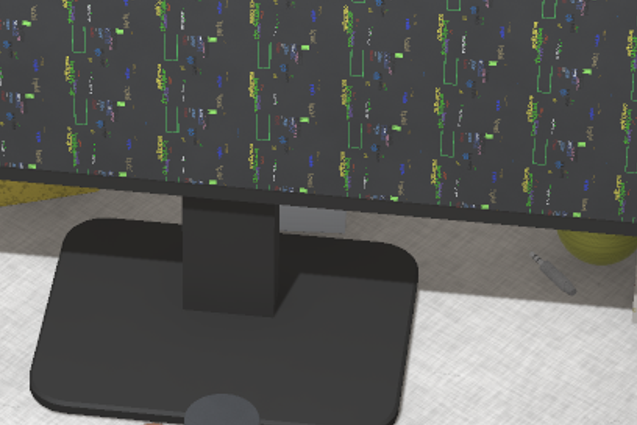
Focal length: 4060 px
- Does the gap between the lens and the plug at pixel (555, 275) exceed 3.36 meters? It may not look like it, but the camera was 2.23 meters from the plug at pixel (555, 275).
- No
